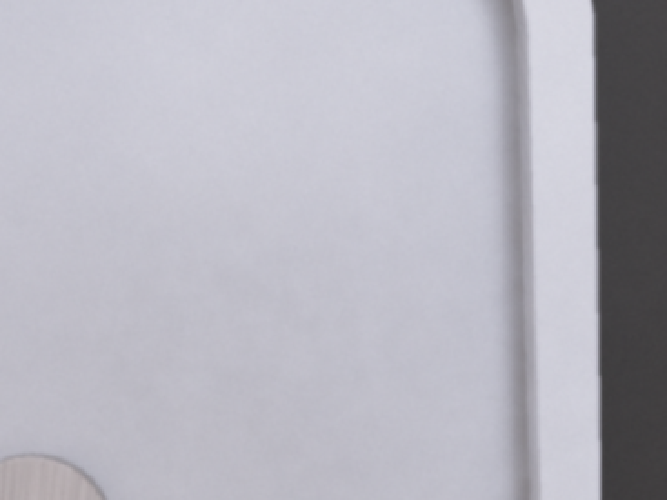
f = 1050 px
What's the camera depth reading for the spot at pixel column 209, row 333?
14.6 cm

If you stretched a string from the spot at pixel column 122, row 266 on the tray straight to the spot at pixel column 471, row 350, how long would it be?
5 cm

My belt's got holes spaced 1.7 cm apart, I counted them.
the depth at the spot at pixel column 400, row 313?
14.5 cm

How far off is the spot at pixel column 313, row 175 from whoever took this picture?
14.2 cm

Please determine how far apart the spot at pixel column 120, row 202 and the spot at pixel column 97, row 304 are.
1.5 cm

